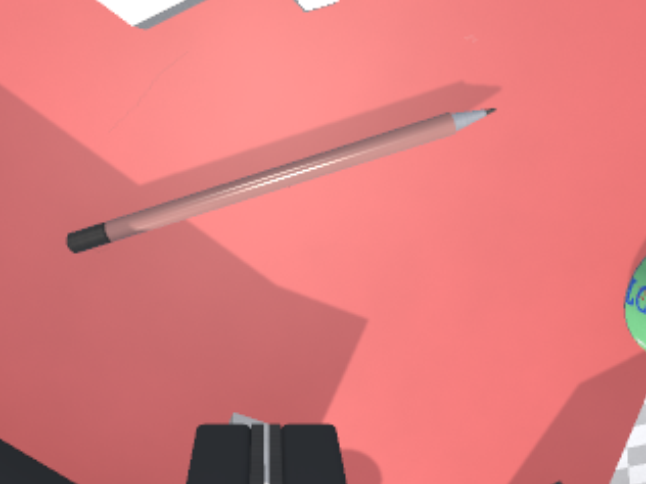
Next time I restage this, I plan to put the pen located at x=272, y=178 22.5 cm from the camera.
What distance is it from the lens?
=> 18.2 cm from the camera.
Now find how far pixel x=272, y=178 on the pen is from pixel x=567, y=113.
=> About 9.7 cm apart.
